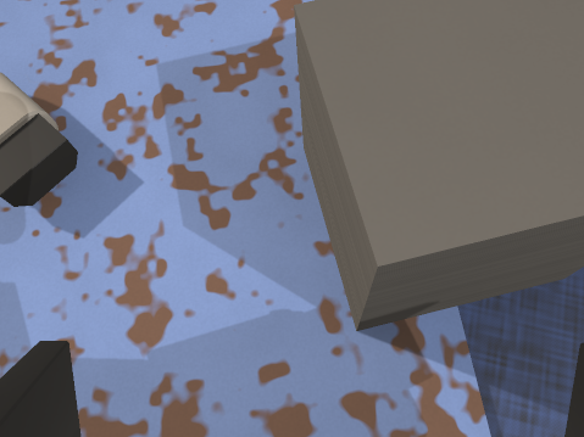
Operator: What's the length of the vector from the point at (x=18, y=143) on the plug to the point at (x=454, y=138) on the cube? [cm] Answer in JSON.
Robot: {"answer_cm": 11.7}
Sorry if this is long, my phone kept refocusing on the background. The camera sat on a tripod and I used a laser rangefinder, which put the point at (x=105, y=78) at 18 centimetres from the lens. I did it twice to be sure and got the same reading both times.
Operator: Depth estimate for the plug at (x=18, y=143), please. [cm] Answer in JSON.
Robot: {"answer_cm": 15.4}
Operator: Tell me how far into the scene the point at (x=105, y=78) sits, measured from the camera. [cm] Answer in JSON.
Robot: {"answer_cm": 18}
